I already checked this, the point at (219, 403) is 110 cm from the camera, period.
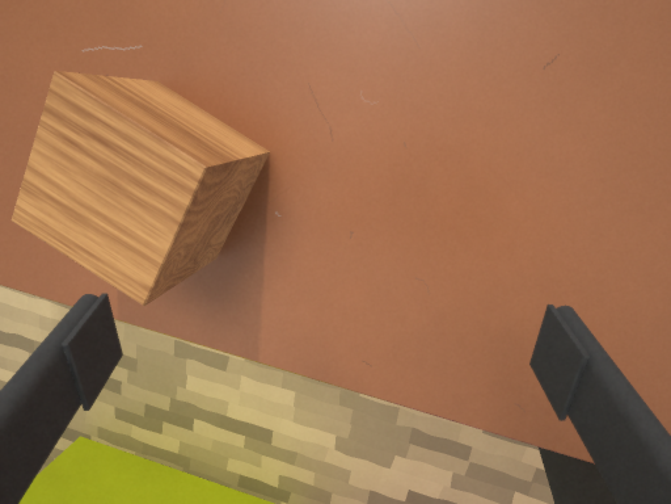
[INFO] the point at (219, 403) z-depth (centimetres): 110
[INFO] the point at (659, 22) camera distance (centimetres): 12.2
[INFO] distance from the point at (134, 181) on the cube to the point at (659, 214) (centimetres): 14.9
